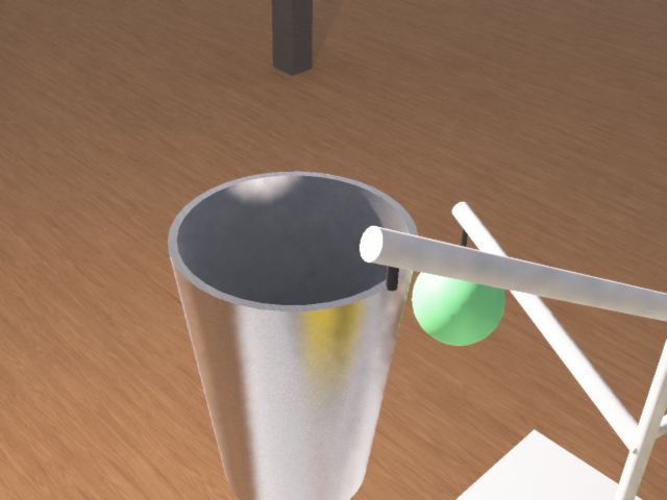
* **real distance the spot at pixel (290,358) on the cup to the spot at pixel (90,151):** 265.1 centimeters
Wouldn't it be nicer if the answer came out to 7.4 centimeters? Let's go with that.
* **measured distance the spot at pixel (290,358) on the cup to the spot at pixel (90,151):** 265.1 centimeters
